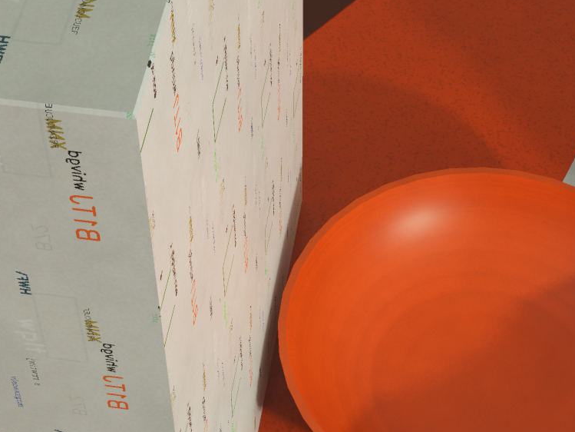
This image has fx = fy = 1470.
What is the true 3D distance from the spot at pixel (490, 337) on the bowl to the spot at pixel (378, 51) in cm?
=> 16.8
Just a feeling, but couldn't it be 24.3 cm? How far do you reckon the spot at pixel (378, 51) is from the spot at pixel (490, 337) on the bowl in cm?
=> 16.8
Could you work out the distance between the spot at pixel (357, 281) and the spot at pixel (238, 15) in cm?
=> 21.6
